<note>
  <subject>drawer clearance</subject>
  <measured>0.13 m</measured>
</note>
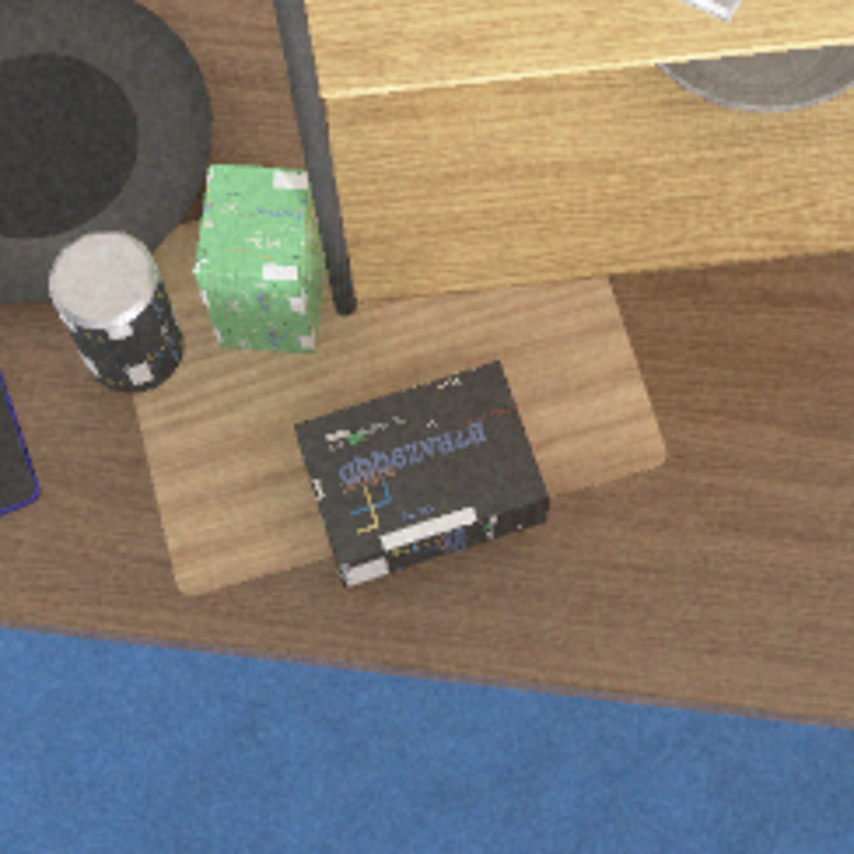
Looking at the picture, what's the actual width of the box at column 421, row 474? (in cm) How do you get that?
Distance ≈ 125.5 cm
Opposite edges: (320, 505), (527, 438)
Size in the image = √((527 - 320)² + (505 - 438)²) = 218 px
Focal length ≈ 2020 px
Physical size = distance · size in the image / focal length = 125.5 · 218 / 2020 = 13.5 cm
